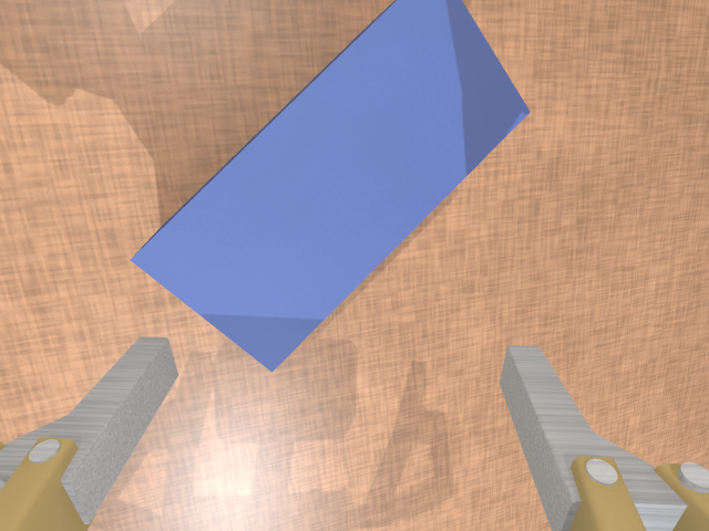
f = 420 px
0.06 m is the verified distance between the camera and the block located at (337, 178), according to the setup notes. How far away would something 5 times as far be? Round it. 0.3 m.
